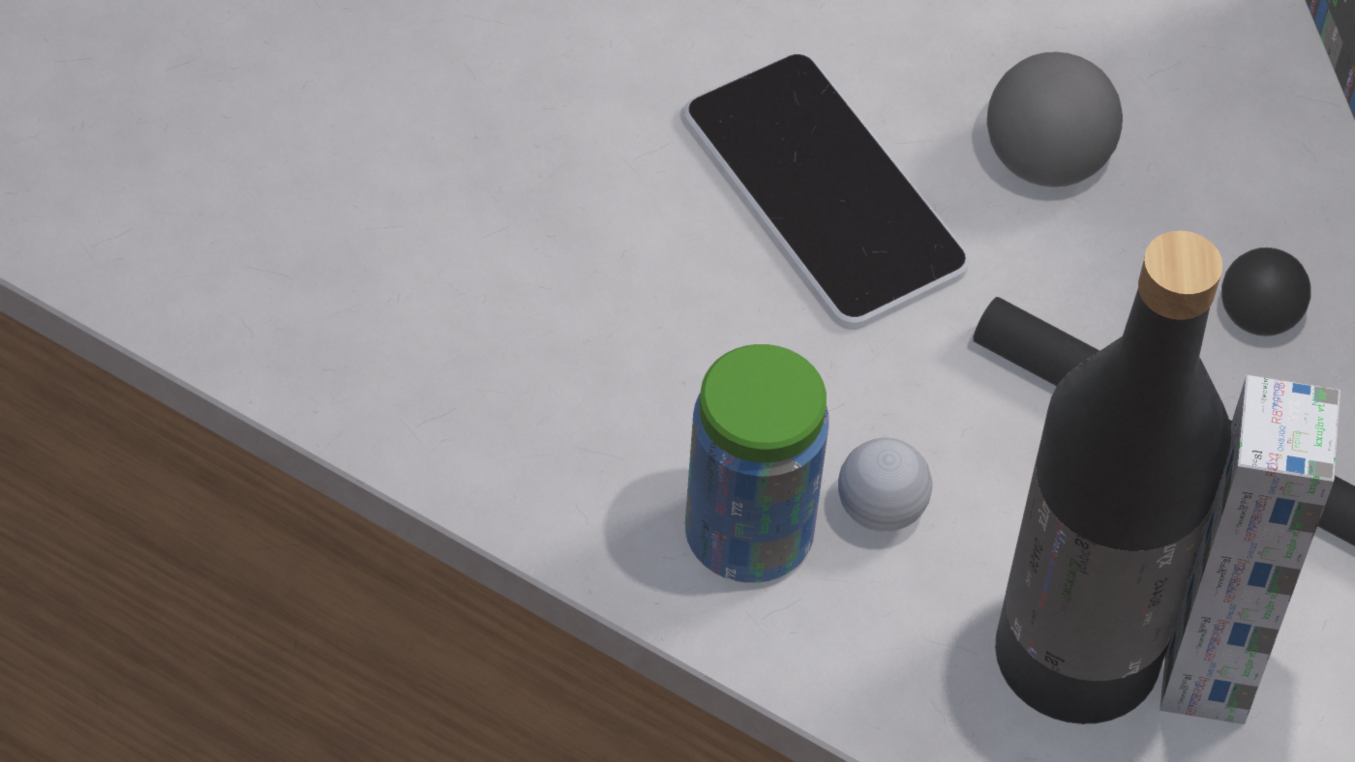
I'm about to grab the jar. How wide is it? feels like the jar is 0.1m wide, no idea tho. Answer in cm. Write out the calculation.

Depth: about 151.4 cm
Opposite edges: (690, 454), (821, 472)
Apparent span = sqrt((821 - 690)^2 + (472 - 454)^2) = 132 px
Focal length: about 3430 px
True span = depth * apparent span / focal length = 151.4 * 132 / 3430 = 5.8 cm
